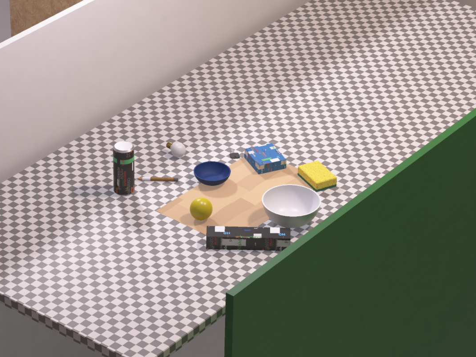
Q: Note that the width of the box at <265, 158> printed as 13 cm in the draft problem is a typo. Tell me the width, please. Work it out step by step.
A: Depth: about 467.6 cm
Edge pixels: (248, 162), (282, 155)
Apparent size = sqrt((282 - 248)^2 + (162 - 155)^2) = 35 px
Focal length: about 1800 px
Actual size = depth * apparent size / focal length = 467.6 * 35 / 1800 = 9.1 cm
